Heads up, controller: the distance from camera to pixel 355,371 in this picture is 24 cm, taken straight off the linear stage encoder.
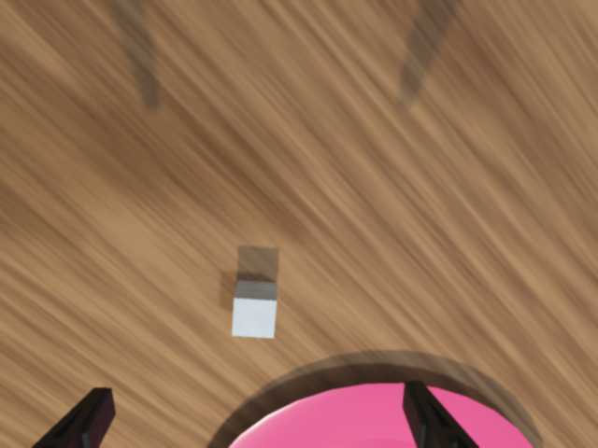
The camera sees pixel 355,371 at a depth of 24 cm.
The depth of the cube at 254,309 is 20.3 cm.
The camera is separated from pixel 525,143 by 20.5 cm.
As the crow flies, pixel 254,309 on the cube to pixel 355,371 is 7.8 cm.
